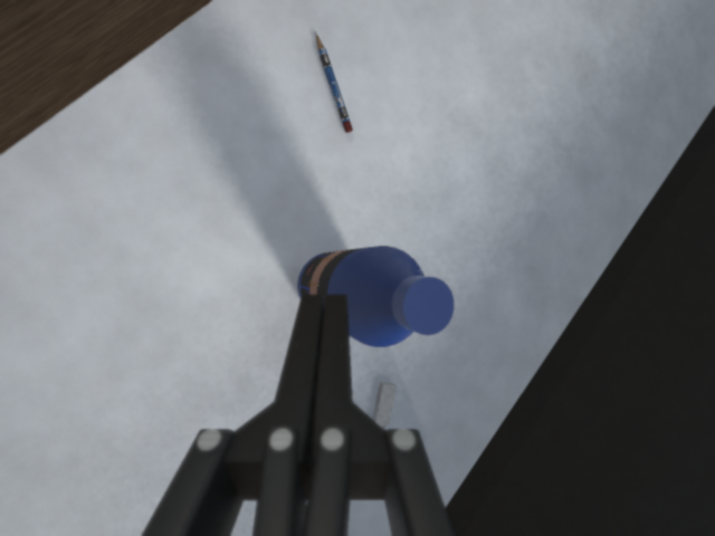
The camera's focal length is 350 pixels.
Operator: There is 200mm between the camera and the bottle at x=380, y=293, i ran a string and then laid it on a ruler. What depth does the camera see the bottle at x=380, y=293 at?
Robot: That's 200mm.
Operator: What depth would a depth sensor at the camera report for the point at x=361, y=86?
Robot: That's 366mm.
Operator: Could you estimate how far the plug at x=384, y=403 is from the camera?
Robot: 368mm from the camera.
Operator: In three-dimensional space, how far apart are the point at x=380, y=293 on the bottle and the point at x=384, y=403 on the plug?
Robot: 213mm
